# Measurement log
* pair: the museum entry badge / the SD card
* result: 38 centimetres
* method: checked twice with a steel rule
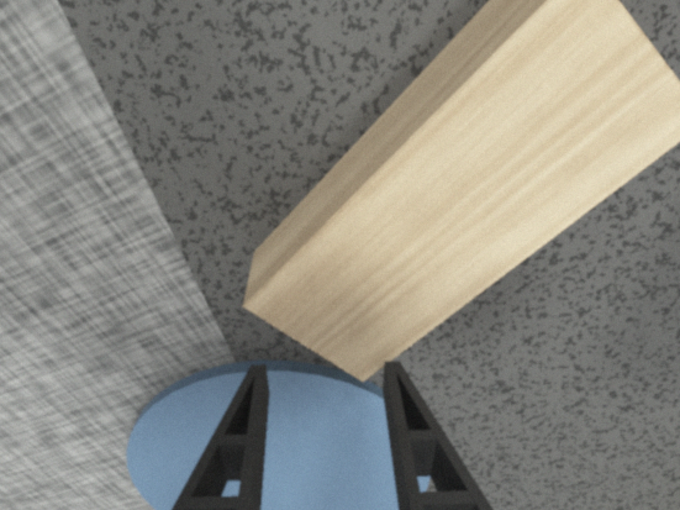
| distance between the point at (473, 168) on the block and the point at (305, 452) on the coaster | 10.9 centimetres |
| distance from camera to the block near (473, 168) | 8.3 centimetres |
